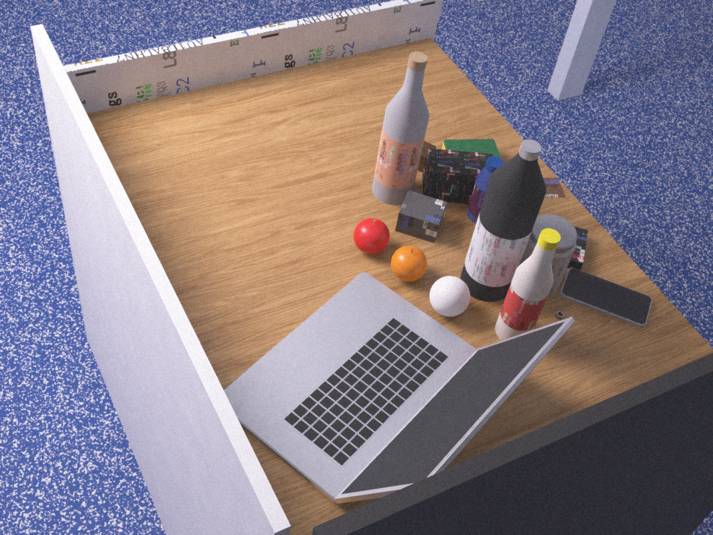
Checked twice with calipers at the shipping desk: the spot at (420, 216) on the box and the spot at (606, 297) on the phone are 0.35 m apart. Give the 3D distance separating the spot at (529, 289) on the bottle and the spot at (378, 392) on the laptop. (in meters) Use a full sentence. Between the spot at (529, 289) on the bottle and the spot at (378, 392) on the laptop, the distance is 0.28 m.
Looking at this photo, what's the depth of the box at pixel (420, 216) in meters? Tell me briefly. The depth of the box at pixel (420, 216) is 1.6 m.
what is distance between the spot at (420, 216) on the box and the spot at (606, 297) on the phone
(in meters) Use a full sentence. The Euclidean distance from the spot at (420, 216) on the box to the spot at (606, 297) on the phone measures 0.35 m.
